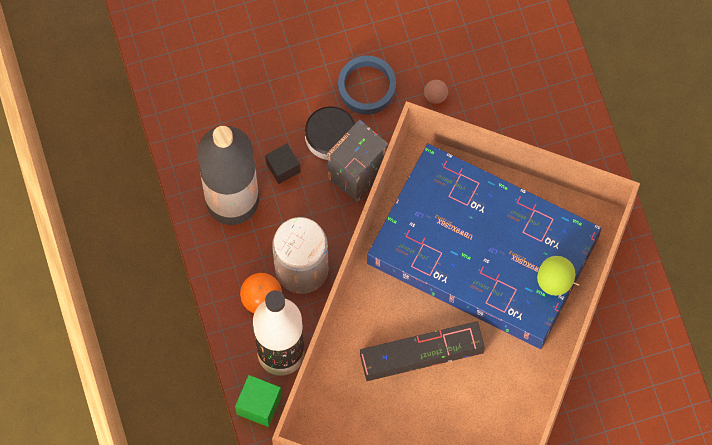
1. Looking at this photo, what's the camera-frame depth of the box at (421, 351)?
approx. 4.36 m
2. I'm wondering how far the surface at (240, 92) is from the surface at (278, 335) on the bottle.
approx. 0.53 m
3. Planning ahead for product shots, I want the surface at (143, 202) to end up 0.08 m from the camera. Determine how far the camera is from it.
approx. 5.4 m
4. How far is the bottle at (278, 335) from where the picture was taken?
approx. 4.2 m
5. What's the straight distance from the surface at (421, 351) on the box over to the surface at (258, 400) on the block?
approx. 0.27 m
